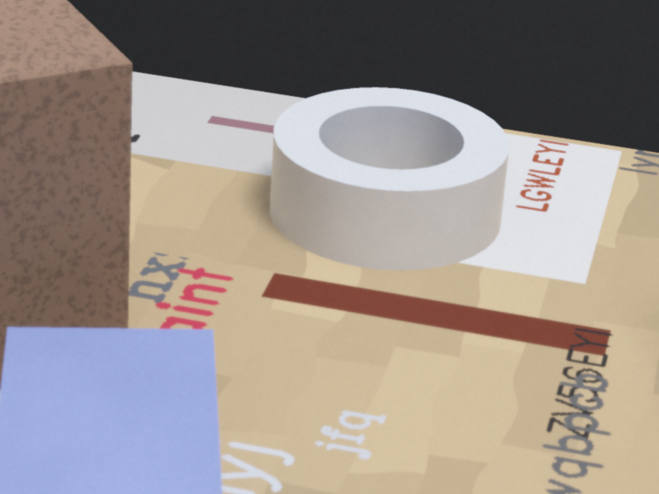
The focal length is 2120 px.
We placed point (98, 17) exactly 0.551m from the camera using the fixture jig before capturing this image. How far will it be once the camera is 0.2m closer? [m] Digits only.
0.351

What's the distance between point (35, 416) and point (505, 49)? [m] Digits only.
0.296

